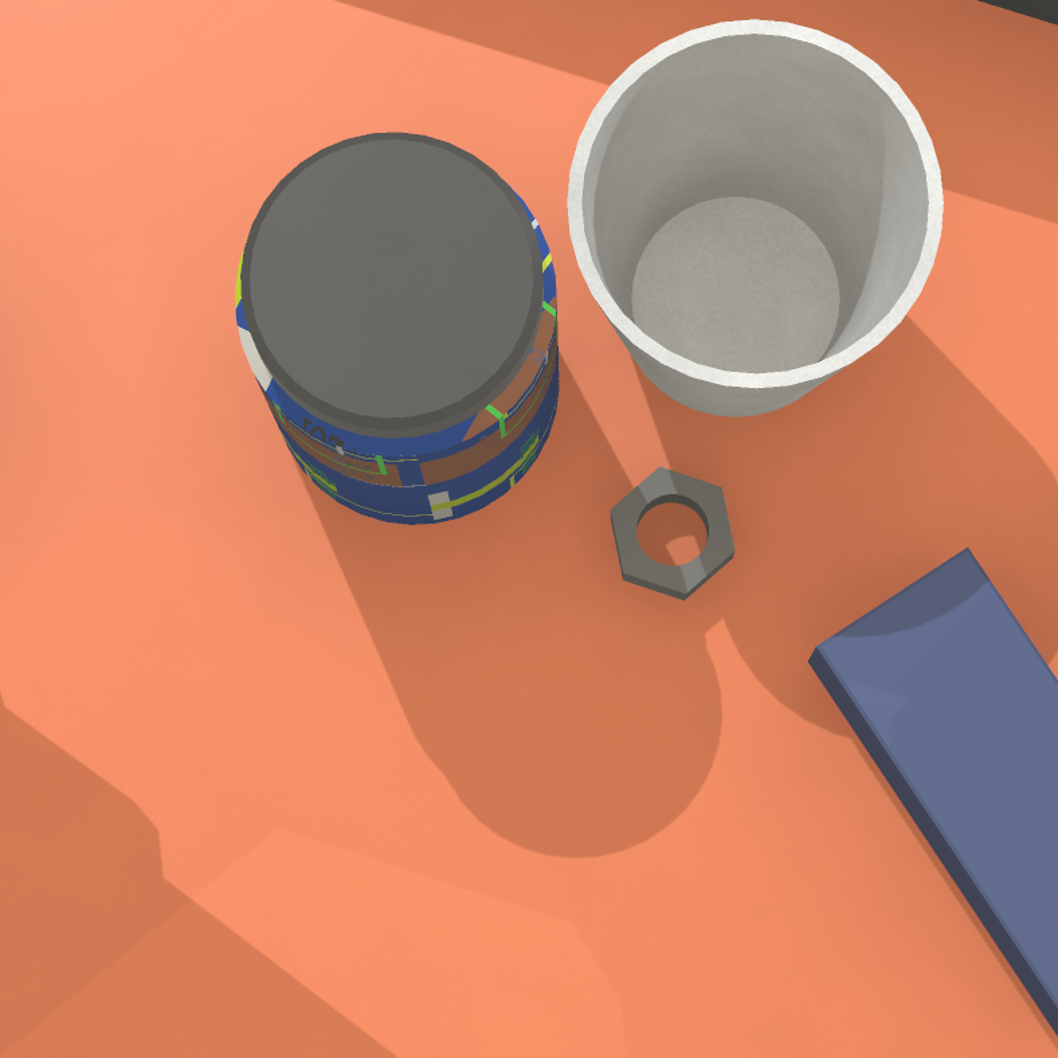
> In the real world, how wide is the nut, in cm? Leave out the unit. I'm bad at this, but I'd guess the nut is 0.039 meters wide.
2.9
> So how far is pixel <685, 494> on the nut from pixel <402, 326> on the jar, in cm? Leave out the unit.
13
